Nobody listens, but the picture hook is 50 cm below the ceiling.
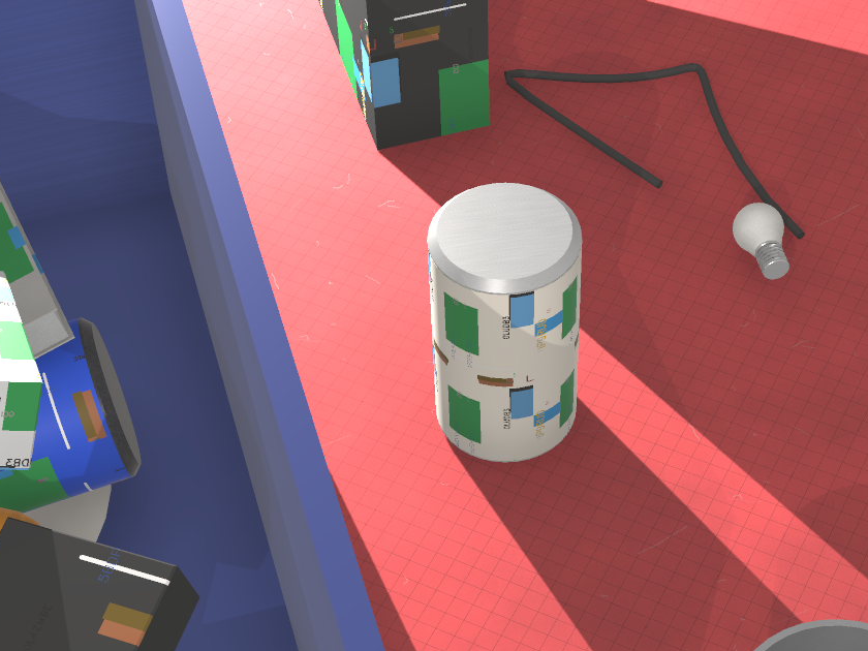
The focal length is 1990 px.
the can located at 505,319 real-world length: 13.1 cm
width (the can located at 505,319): 6.4 cm
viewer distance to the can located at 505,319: 84.2 cm
